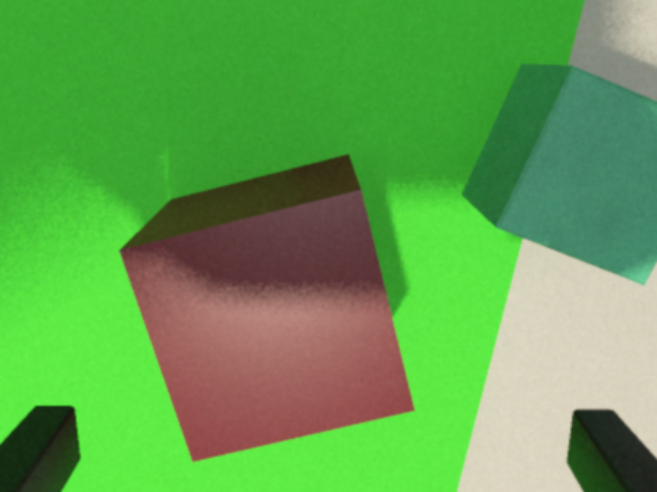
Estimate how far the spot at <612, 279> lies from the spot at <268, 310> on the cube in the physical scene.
about 11.5 cm
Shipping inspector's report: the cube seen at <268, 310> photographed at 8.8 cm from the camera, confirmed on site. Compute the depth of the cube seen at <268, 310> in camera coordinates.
8.8 cm
